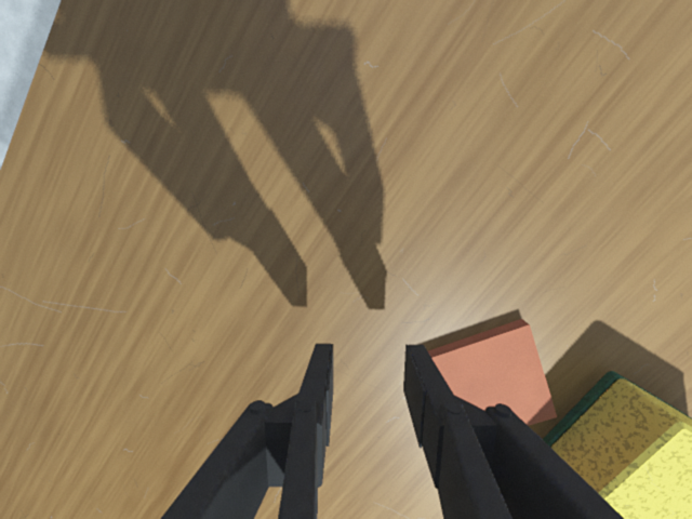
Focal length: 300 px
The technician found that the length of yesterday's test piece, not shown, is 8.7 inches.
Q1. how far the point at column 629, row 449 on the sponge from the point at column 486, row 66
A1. 7.6 inches

